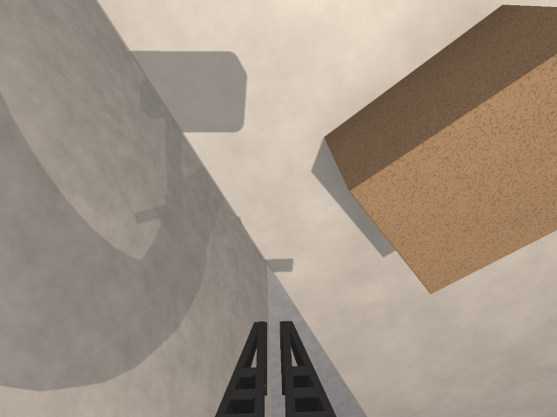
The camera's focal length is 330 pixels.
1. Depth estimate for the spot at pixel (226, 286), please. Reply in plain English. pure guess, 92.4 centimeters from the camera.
100.8 centimeters, roughly.
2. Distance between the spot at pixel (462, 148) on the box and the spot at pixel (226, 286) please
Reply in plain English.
approx 90.1 centimeters
